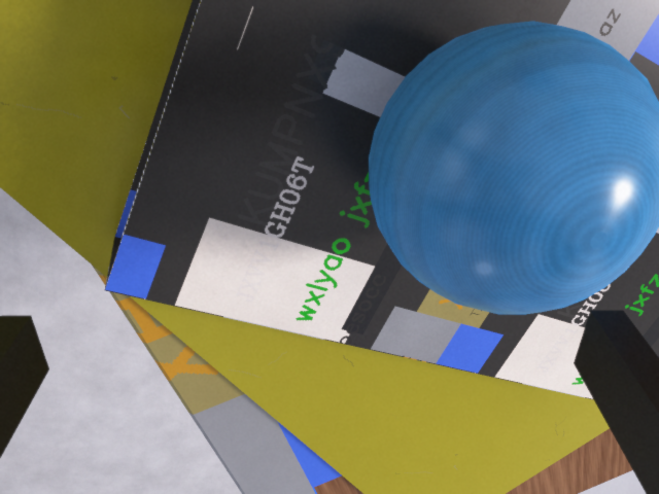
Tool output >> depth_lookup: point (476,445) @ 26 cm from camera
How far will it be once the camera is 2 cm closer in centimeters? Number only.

24

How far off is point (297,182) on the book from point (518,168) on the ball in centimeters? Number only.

6

